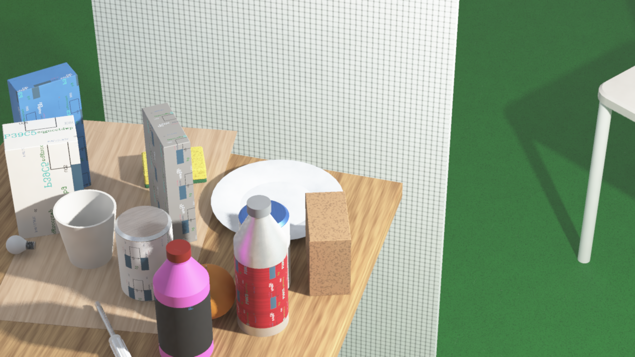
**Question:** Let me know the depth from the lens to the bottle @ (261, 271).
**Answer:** The depth is 1.74 m.

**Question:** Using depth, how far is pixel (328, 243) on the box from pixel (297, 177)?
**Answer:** It comes to 0.27 m.

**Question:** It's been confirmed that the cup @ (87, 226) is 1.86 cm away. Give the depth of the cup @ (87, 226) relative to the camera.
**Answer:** About 1.86 m, going by the photo. Is 1.86 cm a typo?

